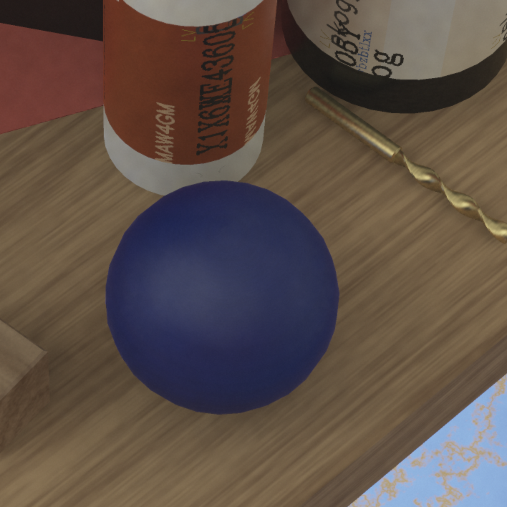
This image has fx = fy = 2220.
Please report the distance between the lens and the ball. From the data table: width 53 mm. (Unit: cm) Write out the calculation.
Actual size = 5.3 cm (as stated)
Endpoints: (106, 282), (337, 311)
Apparent size = sqrt((337 - 106)^2 + (311 - 282)^2) = 233 px
Depth = focal length * actual size / apparent size = 2220 * 5.3 / 233 = 50.5 cm
